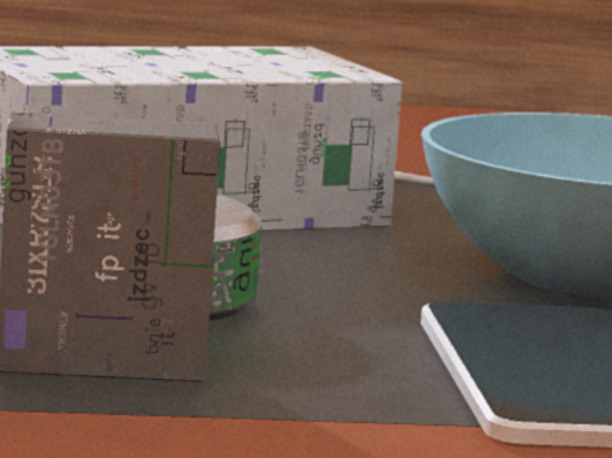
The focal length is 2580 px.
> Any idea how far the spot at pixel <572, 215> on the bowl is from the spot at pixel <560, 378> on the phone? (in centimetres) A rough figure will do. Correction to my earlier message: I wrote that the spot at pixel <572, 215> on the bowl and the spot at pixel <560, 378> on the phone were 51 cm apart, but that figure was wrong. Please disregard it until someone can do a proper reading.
12
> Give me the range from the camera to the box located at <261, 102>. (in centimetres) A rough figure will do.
108
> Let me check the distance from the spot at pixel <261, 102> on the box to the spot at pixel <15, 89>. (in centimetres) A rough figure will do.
10
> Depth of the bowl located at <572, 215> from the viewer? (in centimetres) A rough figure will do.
97
